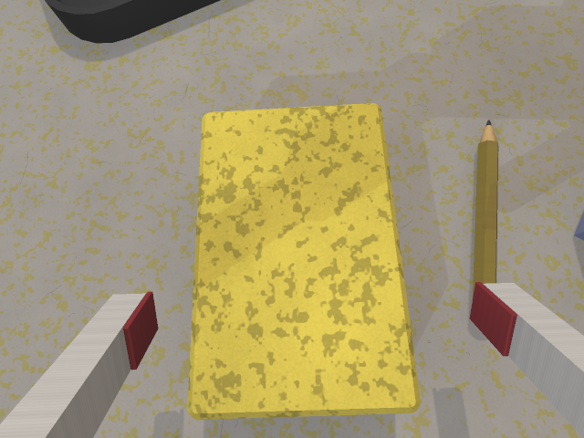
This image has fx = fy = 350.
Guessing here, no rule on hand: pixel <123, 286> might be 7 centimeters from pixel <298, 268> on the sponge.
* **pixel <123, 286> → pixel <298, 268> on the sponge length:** 9 centimeters.
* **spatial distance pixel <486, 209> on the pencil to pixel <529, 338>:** 8 centimeters.
